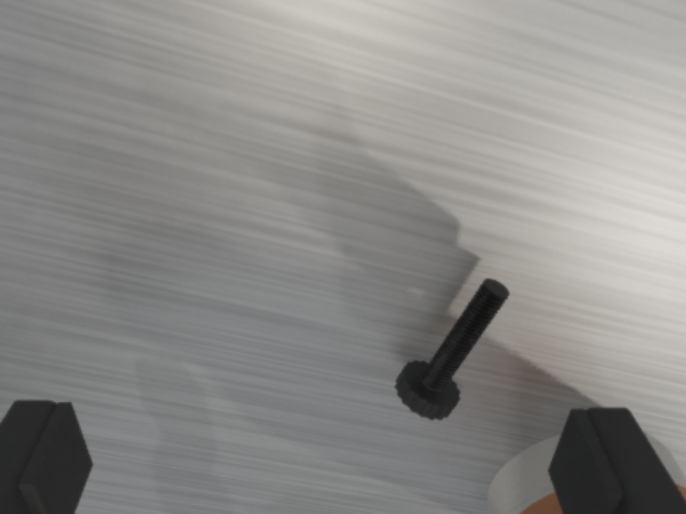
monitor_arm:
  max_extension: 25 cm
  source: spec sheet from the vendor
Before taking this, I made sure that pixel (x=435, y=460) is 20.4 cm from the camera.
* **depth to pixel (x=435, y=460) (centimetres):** 20.4
